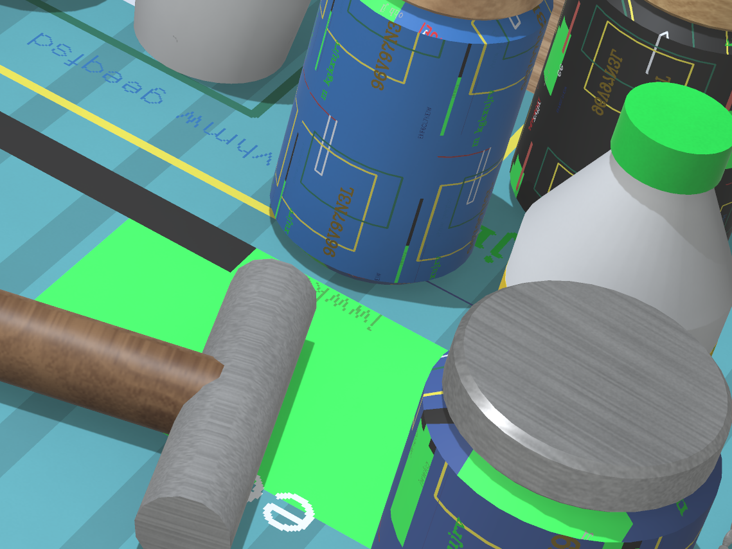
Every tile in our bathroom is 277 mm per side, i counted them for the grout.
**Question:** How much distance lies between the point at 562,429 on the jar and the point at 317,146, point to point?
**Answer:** 221 mm

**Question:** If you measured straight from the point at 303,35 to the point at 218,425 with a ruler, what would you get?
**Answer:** 241 mm

